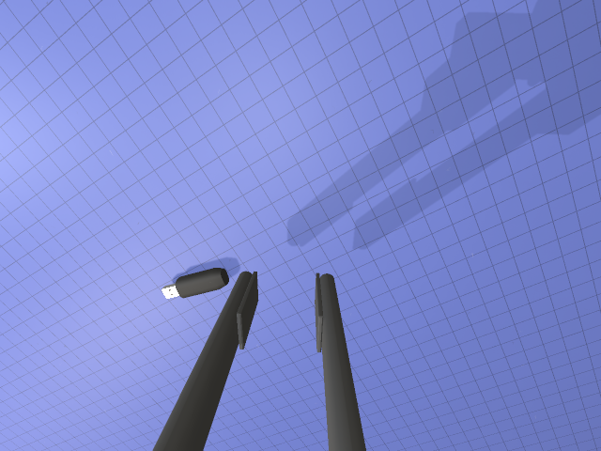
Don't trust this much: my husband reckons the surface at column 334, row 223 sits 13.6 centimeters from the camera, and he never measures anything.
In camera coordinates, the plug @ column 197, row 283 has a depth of 16.7 centimeters.
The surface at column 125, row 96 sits 14.3 centimeters from the camera.
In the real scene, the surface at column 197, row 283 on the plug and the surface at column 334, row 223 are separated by 9.9 centimeters, point to point.
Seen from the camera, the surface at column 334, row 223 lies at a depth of 16.2 centimeters.
